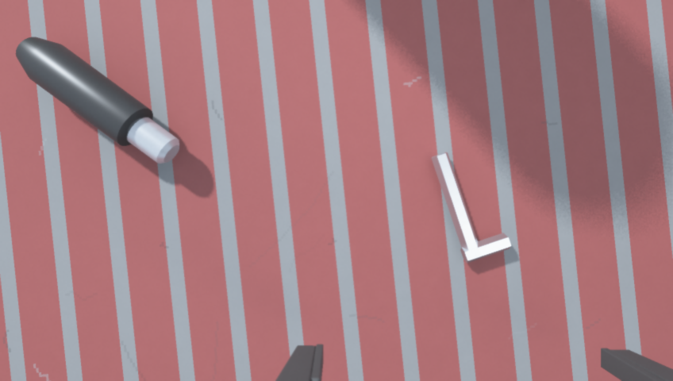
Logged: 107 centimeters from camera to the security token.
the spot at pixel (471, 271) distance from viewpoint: 13 centimeters
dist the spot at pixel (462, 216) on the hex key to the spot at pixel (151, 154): 10 centimeters
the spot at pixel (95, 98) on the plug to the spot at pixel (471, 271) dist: 13 centimeters
